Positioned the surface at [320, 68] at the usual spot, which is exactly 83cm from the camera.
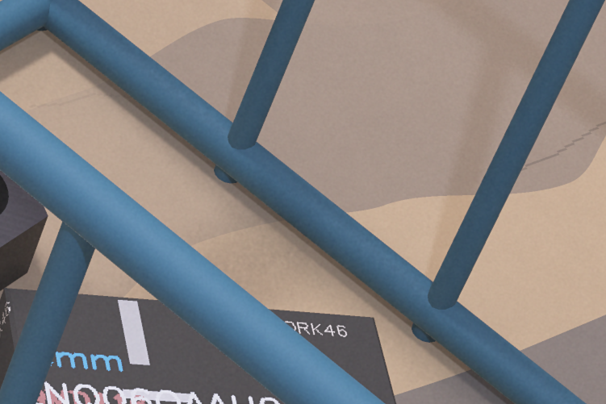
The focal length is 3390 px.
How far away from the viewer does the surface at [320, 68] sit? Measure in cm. 83cm.
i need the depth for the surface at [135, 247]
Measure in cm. 54cm.
